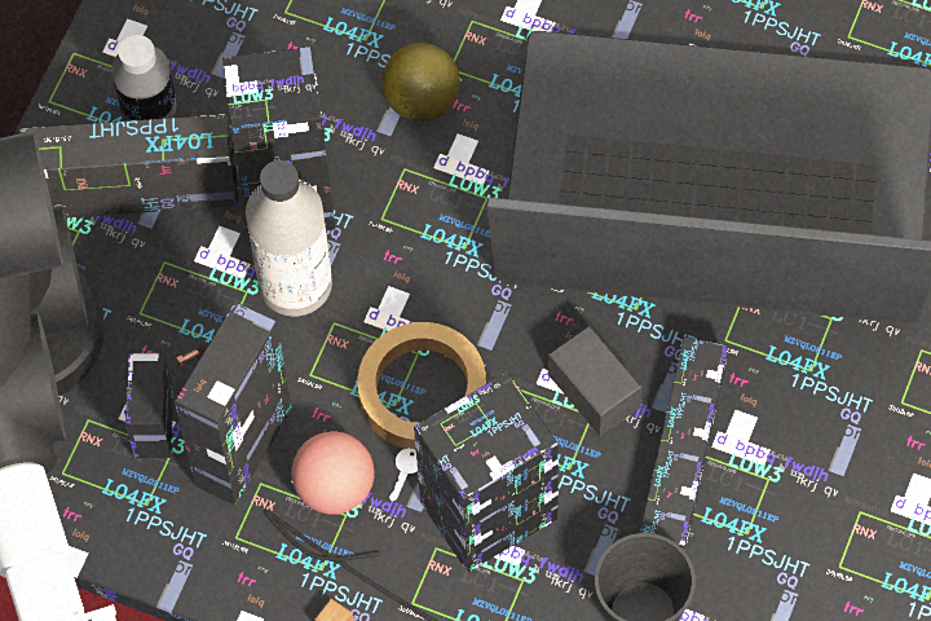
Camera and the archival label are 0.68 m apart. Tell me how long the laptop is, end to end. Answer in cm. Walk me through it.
Distance ≈ 296.1 cm
Edge pixels: (513, 155), (926, 196)
Size in pixels = √((926 − 513)² + (196 − 155)²) = 415 px
Focal length ≈ 3500 px
Real size = distance × size in pixels ÷ focal length = 296.1 × 415 ÷ 3500 = 35.1 cm
